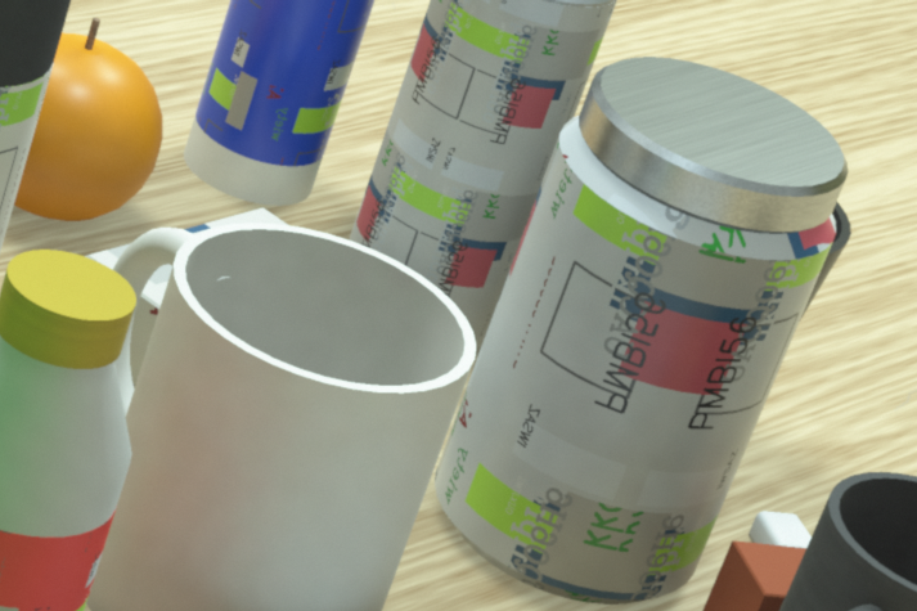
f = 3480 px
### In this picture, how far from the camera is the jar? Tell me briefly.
The camera is separated from the jar by 94.5 cm.

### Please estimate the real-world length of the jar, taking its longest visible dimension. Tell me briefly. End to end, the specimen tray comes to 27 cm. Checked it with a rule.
Along its longest axis, the jar measures 15.5 cm.

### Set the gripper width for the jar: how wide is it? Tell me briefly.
The physical width of the jar comes out to 7.9 cm.

